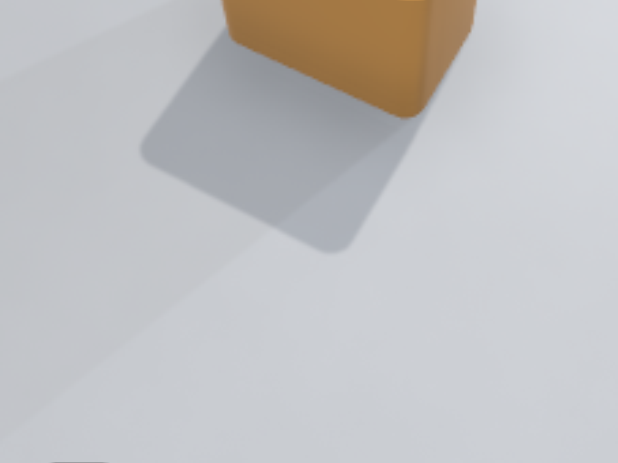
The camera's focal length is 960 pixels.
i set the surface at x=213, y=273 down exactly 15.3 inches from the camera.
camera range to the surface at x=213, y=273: 15.3 inches.
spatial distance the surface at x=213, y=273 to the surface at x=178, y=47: 4.4 inches.
